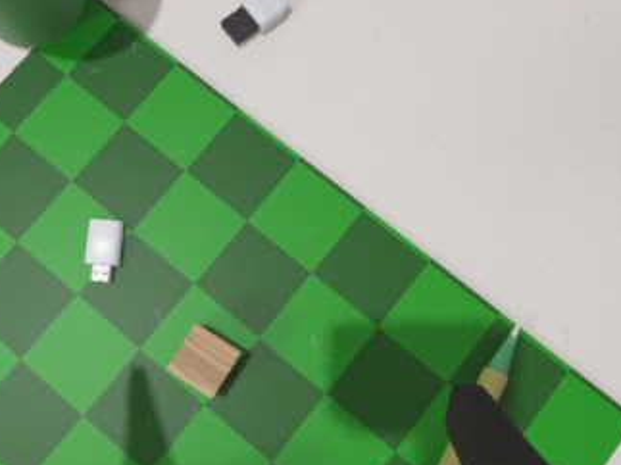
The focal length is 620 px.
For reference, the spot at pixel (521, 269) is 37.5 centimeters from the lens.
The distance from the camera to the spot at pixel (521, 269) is 37.5 centimeters.
